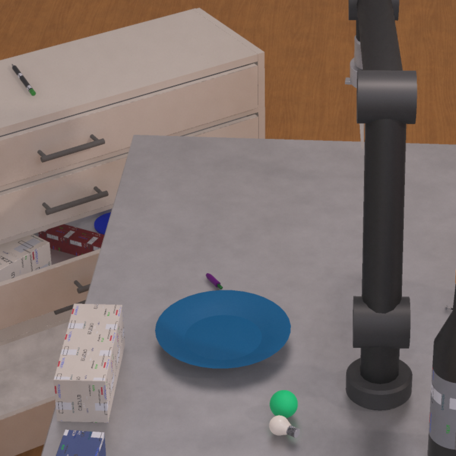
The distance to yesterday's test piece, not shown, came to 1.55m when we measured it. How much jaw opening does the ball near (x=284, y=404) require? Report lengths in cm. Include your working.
Distance from the camera: about 237.2 cm
Opposite edges: (269, 404), (297, 404)
Size in pixels = 297 - 269 = 28 px
Focal length: about 1700 px
True size = distance from the camera * size in pixels / focal length = 237.2 * 28 / 1700 = 3.9 cm
